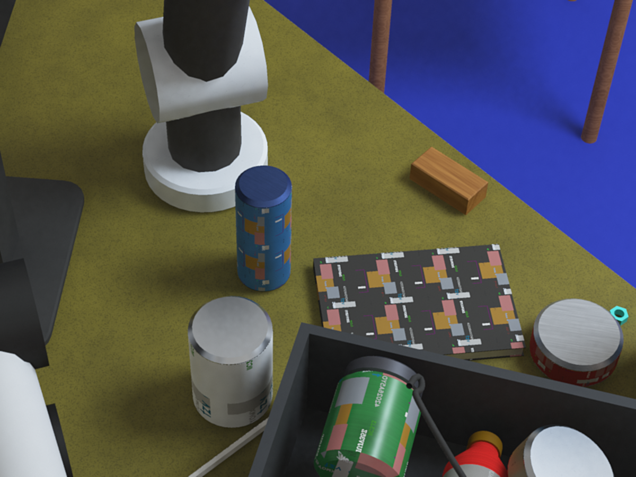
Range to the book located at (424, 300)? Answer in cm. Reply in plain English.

134.7cm or so.

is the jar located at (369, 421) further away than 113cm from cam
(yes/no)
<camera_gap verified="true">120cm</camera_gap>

Yes

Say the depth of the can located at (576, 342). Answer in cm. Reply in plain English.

It's 140.9cm away.

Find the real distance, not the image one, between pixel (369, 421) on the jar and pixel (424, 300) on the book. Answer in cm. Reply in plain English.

Straight line: 29.1cm.

